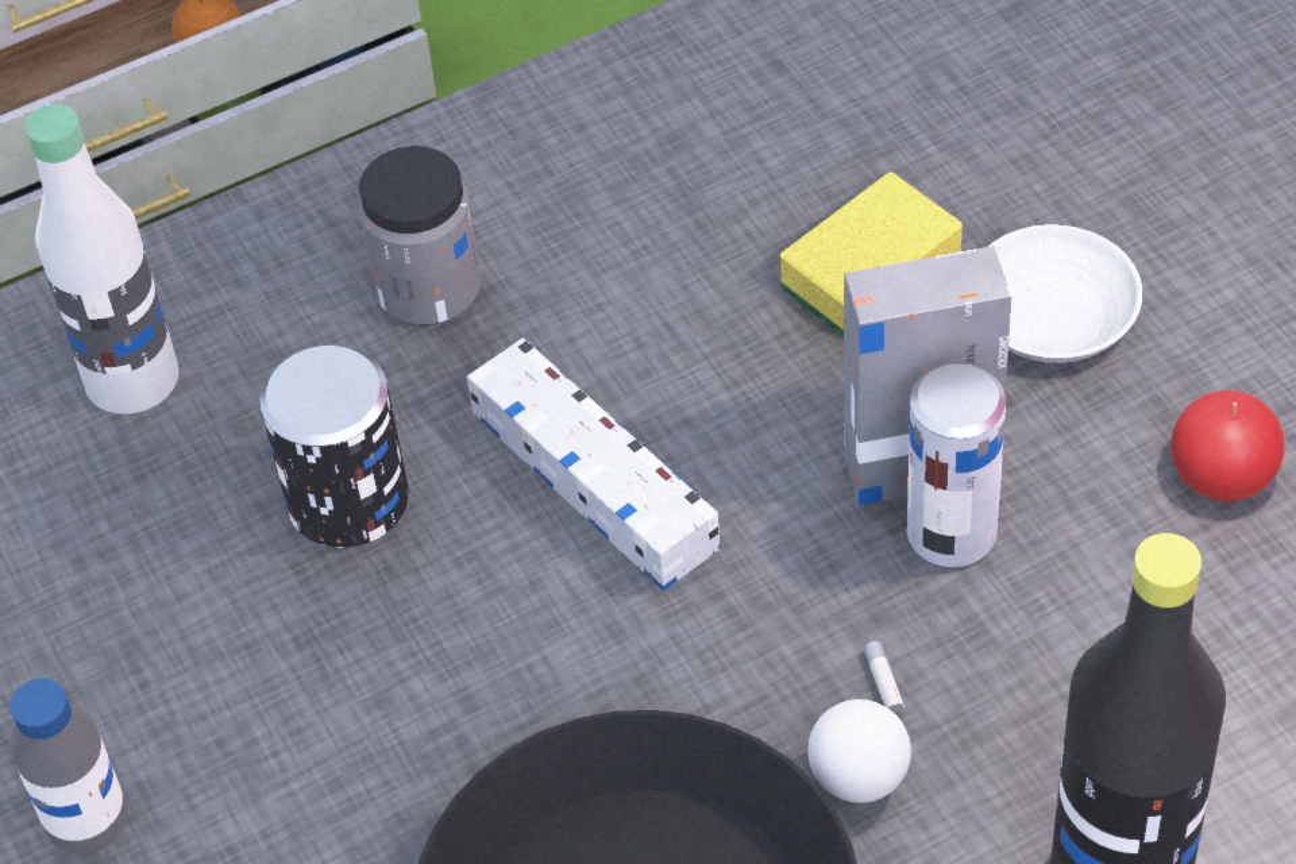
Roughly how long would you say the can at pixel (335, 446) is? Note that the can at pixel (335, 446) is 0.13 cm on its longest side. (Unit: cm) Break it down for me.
0.13 cm can't be right, so I'll go by the picture.
Distance from the camera ≈ 170.6 cm
Edge pixels: (311, 347), (361, 544)
Apparent size = √((361 − 311)² + (544 − 347)²) = 203 px
Focal length ≈ 2900 px
Real size = distance from the camera × apparent size / focal length = 170.6 × 203 / 2900 = 11.9 cm
